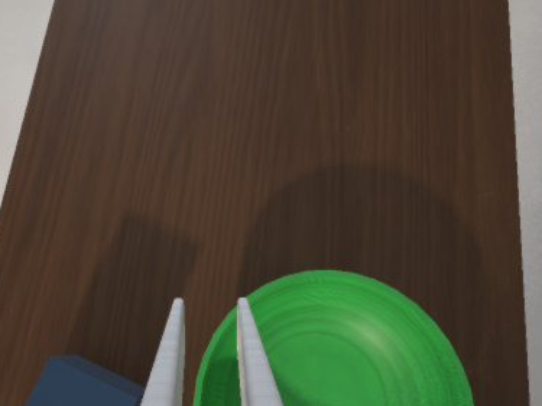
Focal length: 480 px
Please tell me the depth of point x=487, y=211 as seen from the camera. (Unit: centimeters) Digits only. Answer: 29.8
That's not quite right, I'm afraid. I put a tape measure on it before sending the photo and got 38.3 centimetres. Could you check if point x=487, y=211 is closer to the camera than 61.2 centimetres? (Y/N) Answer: Y
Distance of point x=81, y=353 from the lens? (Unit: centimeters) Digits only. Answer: 31.5
